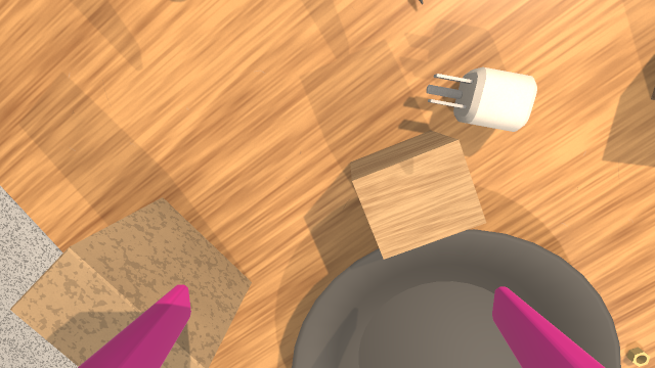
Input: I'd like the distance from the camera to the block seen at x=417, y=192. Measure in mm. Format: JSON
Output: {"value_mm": 167}
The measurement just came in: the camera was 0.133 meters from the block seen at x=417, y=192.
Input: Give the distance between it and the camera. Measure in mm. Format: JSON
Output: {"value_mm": 133}
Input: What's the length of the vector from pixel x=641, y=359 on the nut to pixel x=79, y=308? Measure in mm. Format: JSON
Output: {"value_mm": 260}
